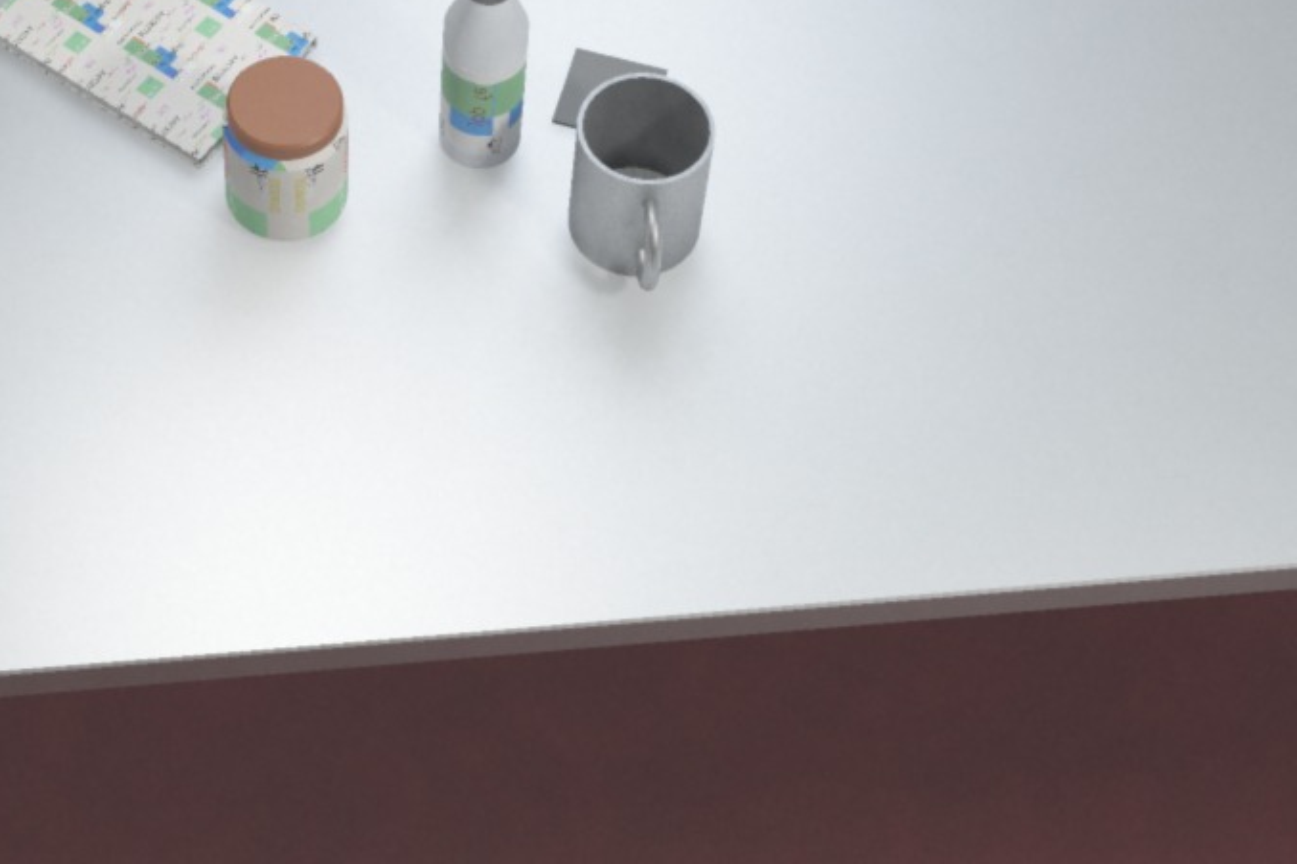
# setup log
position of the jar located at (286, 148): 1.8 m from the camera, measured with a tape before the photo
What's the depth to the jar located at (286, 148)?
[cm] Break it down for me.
Distance ≈ 180.0 cm (from the question)
No estimate is needed, so the answer is 180.0 cm.
